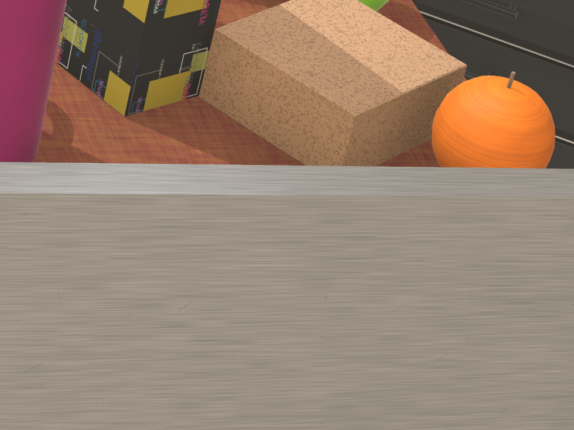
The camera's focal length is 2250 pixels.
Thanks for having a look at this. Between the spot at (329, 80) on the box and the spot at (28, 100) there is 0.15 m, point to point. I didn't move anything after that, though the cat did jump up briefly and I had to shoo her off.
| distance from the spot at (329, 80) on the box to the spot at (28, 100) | 0.15 m. |
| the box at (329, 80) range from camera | 1.04 m. |
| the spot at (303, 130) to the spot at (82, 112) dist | 0.1 m. |
